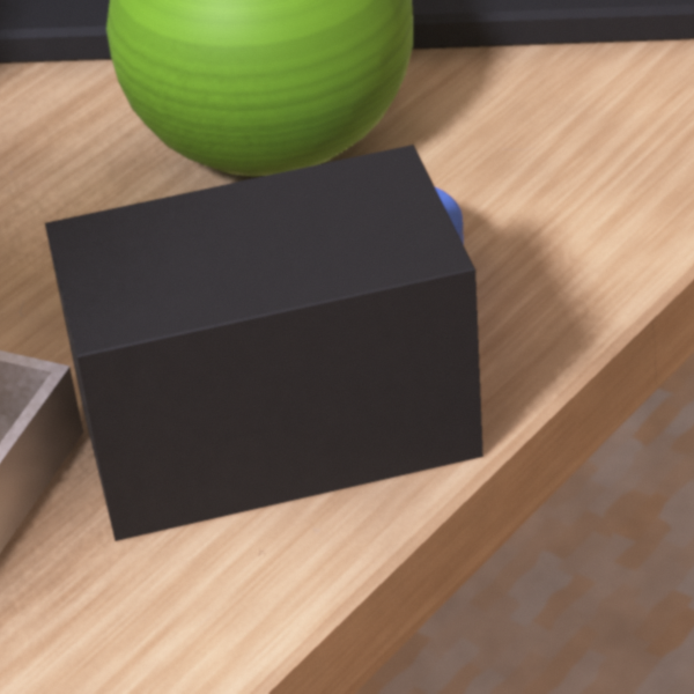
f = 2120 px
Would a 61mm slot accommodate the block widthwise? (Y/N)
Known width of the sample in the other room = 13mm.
N

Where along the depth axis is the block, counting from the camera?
458mm

